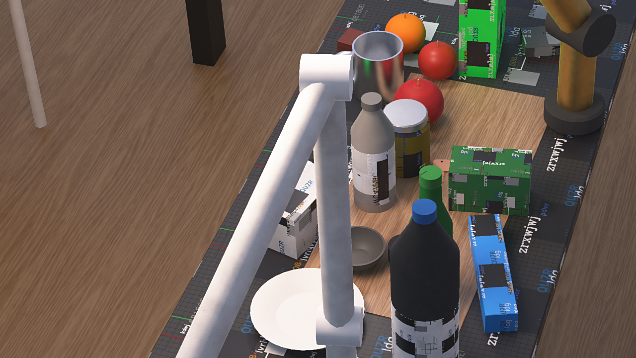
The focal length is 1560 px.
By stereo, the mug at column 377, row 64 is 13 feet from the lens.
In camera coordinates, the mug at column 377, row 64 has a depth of 13 feet.
